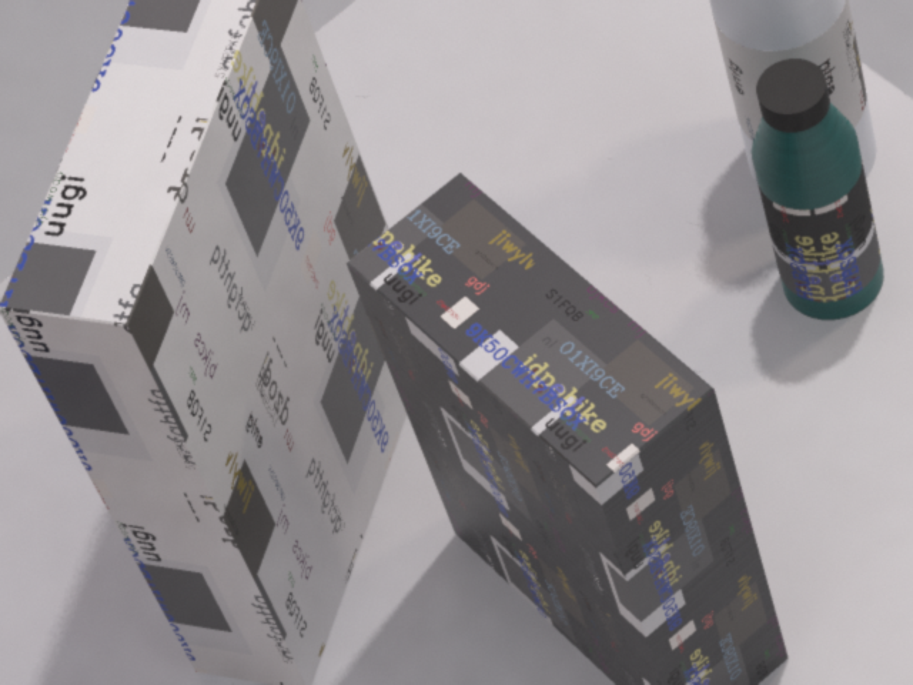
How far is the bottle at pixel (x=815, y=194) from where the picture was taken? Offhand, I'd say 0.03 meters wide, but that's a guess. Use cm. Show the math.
Actual size ≈ 4.5 cm
Endpoints: (763, 200), (864, 177)
Size in pixels = √((864 − 763)² + (200 − 177)²) = 104 px
Focal length ≈ 3630 px
Depth = focal length × actual size ÷ size in pixels = 3630 × 4.5 ÷ 104 = 157.1 cm
